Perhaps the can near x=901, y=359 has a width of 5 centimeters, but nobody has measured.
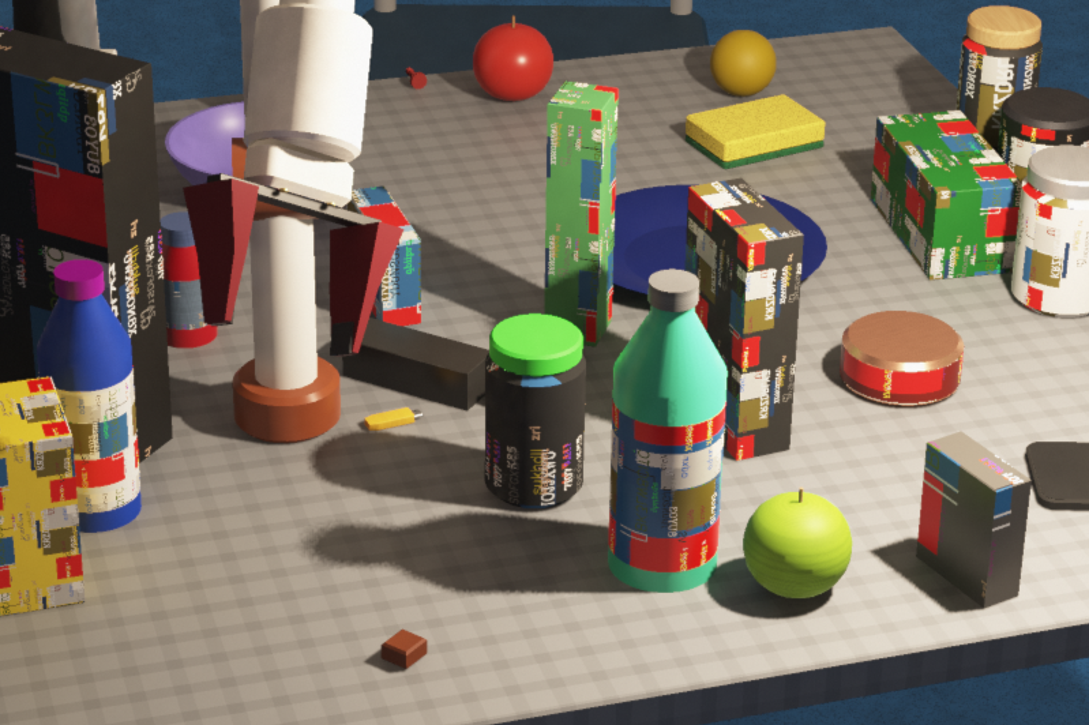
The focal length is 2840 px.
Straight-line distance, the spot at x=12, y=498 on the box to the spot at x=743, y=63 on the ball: 91 centimeters.
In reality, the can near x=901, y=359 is 8 centimeters wide.
